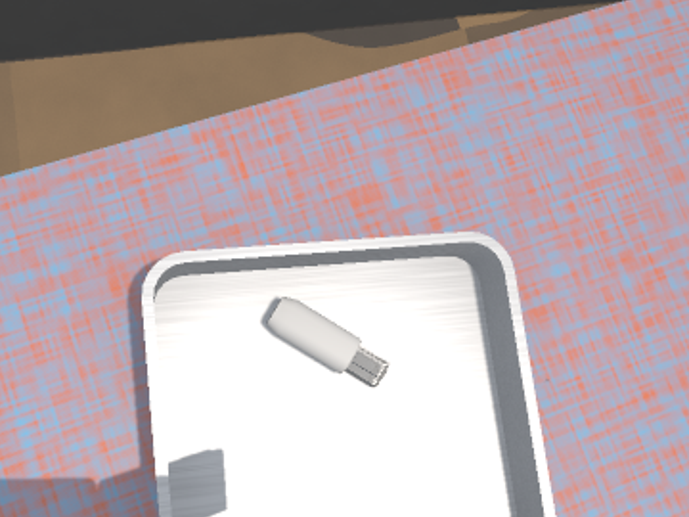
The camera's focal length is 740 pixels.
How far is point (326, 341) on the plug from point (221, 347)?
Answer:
0.044 meters
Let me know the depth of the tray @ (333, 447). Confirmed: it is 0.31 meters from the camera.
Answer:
0.31 meters
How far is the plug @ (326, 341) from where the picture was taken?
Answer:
0.308 meters
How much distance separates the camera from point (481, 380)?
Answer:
0.334 meters
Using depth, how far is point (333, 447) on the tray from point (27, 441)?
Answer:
0.126 meters
